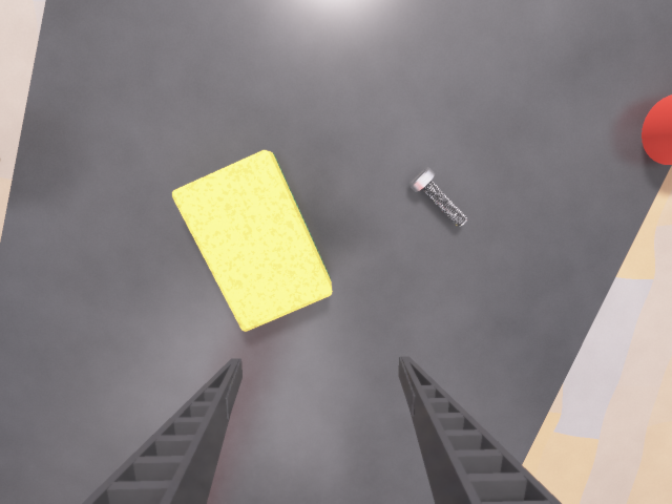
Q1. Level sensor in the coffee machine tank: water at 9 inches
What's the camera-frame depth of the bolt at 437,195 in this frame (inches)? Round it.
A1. Around 9 inches.

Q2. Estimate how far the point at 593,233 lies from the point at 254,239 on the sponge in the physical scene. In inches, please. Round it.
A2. Around 8 inches.

